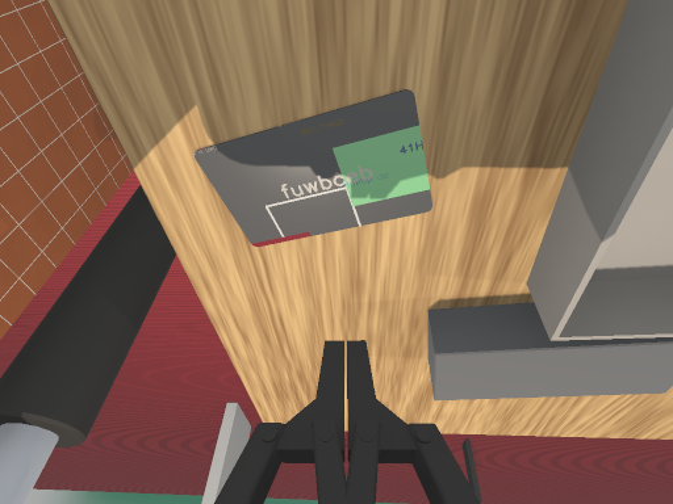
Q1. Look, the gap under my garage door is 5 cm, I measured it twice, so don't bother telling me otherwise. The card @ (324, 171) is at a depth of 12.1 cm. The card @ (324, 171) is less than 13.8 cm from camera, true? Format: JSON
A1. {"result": true}

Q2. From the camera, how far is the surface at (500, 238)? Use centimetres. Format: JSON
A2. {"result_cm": 14}

